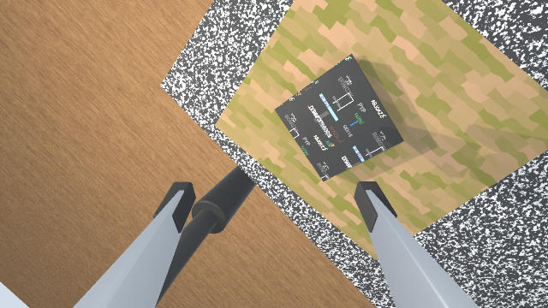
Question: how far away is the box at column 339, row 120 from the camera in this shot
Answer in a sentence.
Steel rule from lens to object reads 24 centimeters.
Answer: That's 24 centimeters.

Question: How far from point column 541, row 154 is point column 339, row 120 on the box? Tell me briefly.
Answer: Straight line: 22.7 centimeters.

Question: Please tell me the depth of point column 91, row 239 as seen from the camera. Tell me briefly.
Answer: 146.7 centimeters from the camera.

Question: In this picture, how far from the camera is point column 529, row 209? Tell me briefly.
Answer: Depth: 25.7 centimeters.

